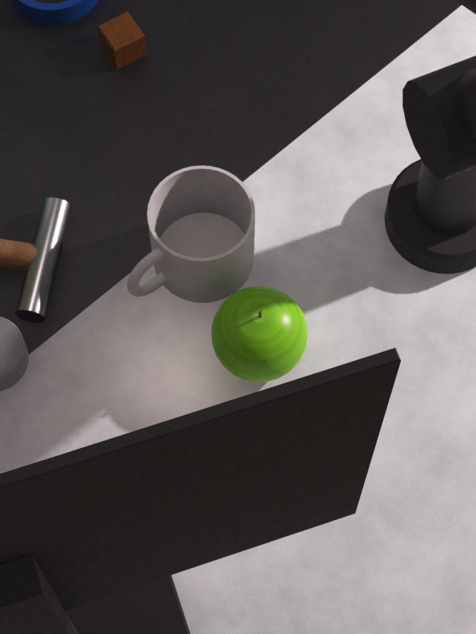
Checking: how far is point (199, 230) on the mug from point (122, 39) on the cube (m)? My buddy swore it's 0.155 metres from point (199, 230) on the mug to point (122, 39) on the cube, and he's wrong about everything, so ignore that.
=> approximately 0.199 metres
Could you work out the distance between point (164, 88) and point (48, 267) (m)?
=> approximately 0.221 metres
